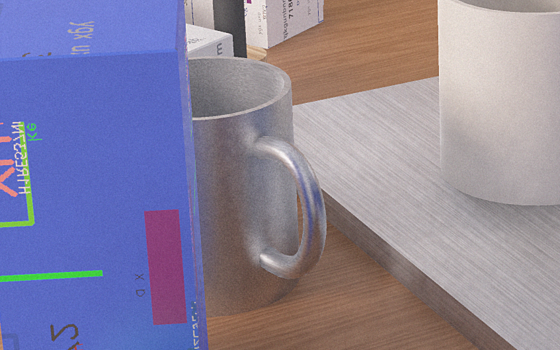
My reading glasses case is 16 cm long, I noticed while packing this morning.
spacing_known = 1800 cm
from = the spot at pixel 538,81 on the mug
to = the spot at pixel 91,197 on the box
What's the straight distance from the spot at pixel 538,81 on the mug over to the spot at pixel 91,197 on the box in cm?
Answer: About 28.5 cm, going by the photo. Is 1800 cm a typo?
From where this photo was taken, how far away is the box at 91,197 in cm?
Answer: 67.9 cm, roughly.
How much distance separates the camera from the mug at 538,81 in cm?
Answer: 89.2 cm from the camera.
